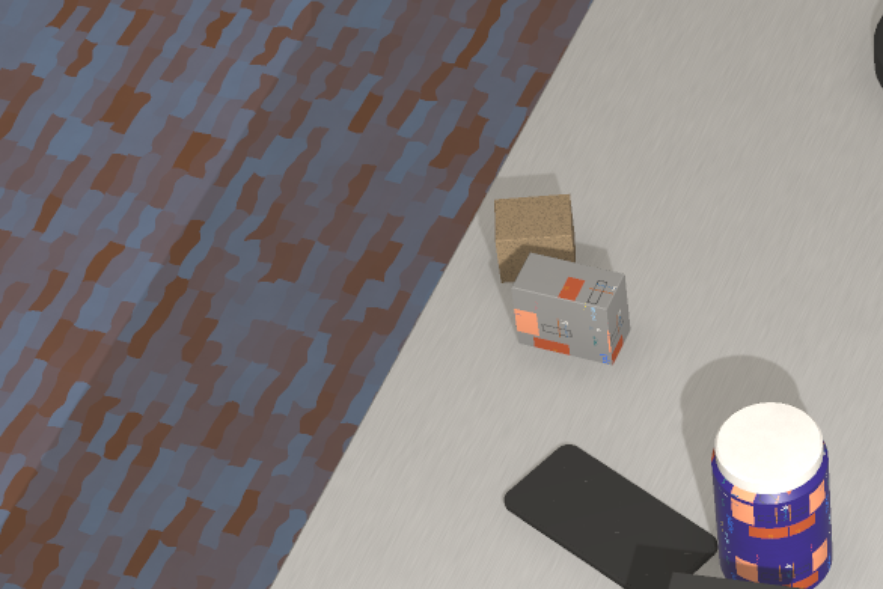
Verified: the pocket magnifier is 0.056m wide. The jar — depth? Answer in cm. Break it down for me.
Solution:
True size ≈ 8.3 cm
Edges: (714, 498), (829, 493)
Apparent size = √((829 − 714)² + (498 − 493)²) = 115 px
Focal length ≈ 3720 px
Depth = focal length × true size / apparent size = 3720 × 8.3 / 115 = 268.5 cm
